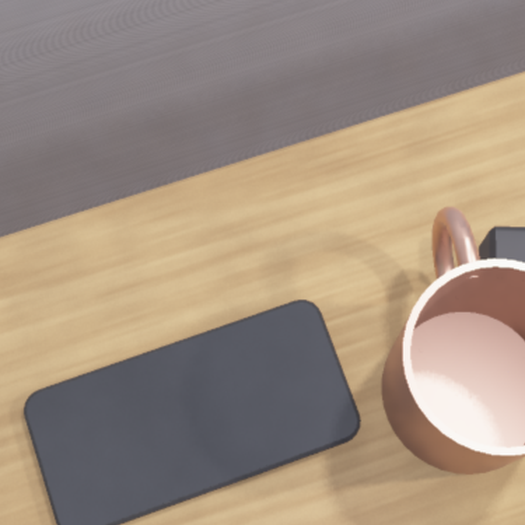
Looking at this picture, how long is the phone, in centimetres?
15.3
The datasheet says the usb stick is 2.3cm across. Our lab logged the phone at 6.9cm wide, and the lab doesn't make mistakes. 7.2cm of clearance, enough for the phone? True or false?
True.
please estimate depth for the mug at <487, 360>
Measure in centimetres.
55
